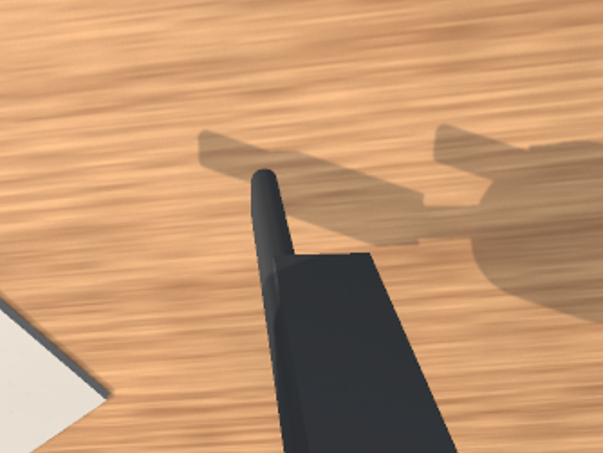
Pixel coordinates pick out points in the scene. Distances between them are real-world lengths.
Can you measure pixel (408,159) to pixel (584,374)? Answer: 13.4cm
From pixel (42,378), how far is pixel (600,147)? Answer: 24.9cm
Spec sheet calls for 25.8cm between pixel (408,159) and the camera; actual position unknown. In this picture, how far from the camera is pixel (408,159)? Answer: 25.7cm
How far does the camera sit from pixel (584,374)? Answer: 31.5cm
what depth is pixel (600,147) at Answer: 26.1cm
